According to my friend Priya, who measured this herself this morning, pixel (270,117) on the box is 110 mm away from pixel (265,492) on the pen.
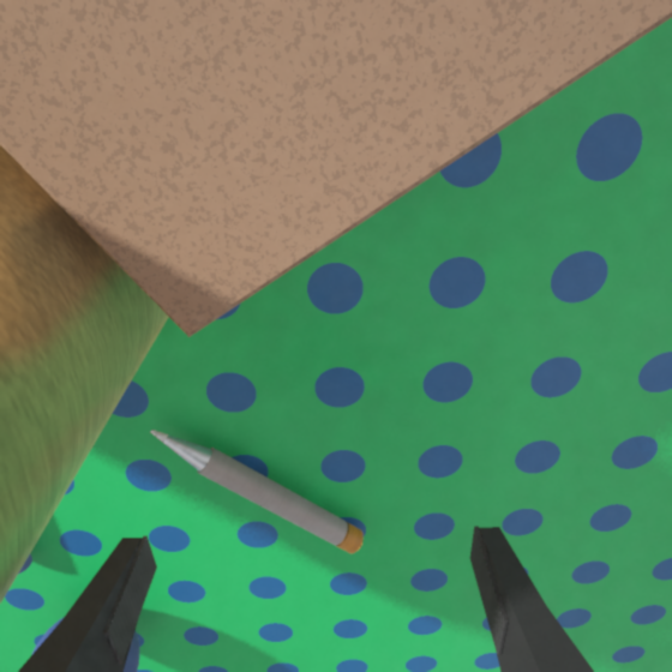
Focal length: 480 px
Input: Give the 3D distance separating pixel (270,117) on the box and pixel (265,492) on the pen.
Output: It comes to 110 mm.
